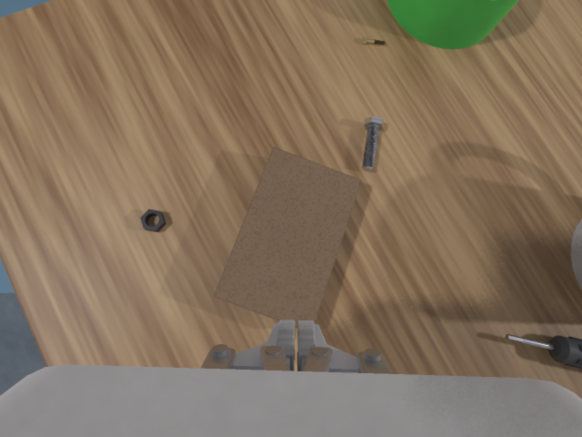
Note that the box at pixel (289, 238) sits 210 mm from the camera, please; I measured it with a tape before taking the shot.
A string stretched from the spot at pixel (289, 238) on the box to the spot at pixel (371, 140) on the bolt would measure 92 mm.
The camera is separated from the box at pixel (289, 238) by 210 mm.
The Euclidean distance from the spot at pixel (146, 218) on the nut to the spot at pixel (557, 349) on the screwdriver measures 272 mm.
